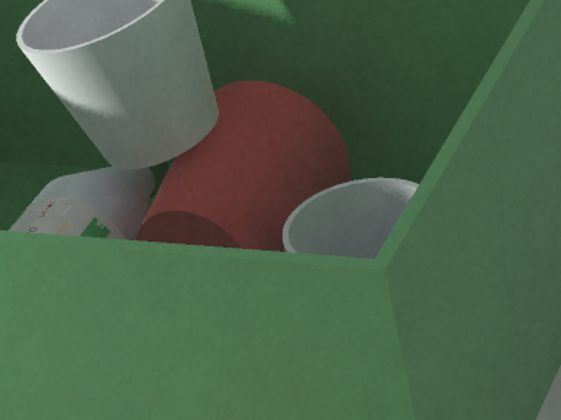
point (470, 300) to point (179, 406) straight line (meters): 0.127
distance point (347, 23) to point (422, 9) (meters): 0.045
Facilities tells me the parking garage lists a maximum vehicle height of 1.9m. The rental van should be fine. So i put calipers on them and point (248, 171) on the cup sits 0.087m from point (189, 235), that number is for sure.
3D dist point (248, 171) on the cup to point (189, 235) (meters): 0.087
